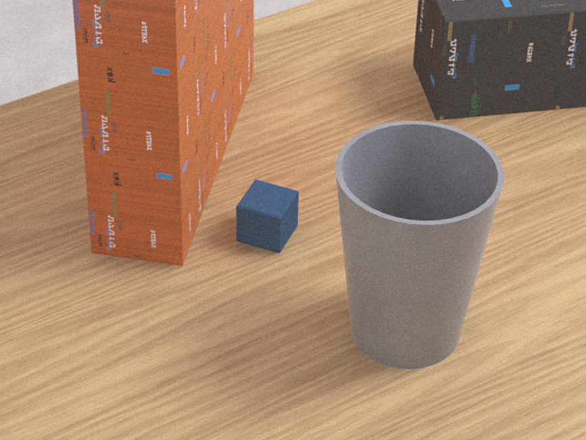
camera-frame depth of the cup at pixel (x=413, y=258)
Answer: Close to 31.6 in.
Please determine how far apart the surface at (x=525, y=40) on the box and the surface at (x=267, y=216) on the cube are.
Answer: ~8.2 in
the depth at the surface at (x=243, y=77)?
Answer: Roughly 40.7 in from the viewpoint.
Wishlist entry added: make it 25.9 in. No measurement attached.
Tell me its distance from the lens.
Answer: The depth is 40.7 in.
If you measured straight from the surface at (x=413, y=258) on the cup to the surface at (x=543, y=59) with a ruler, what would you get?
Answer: About 10.4 in.
